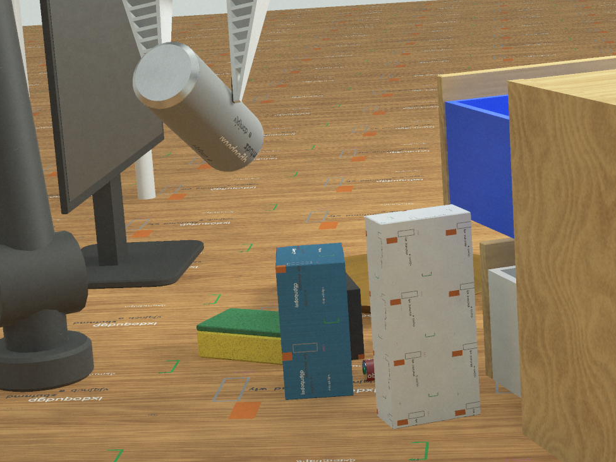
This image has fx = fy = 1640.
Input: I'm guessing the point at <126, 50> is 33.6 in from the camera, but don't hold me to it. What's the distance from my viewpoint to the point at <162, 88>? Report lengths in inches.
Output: 46.4 in
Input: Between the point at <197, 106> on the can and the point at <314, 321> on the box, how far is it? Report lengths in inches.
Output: 15.3 in
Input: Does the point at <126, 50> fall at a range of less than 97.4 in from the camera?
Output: yes
